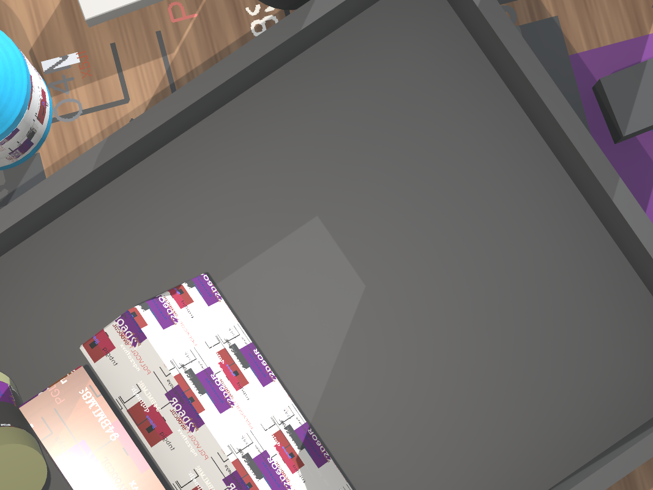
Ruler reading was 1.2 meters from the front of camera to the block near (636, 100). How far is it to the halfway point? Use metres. 0.6 meters.
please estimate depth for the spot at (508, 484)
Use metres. 1.215 meters.
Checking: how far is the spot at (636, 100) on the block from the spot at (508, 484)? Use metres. 0.225 meters.
